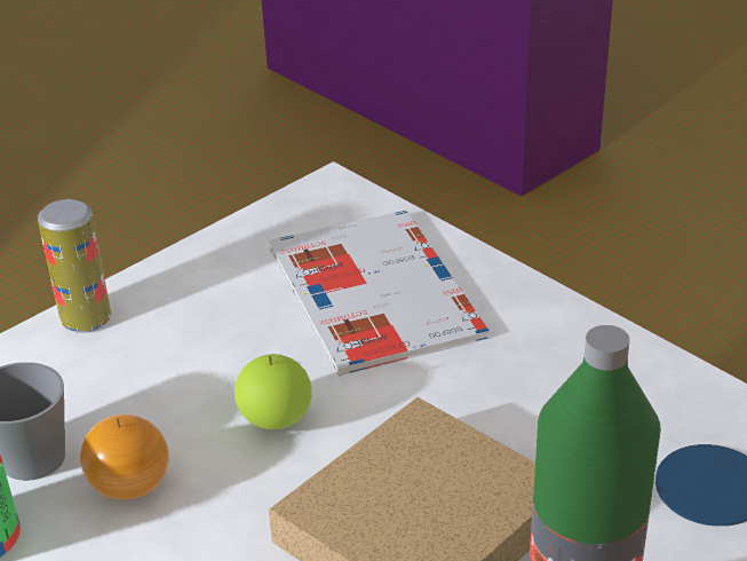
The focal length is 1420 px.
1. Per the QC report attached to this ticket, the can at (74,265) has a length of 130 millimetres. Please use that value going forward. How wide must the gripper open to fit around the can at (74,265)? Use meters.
0.049 m.
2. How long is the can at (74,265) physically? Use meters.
0.13 m.
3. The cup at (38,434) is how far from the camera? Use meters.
1.196 m.
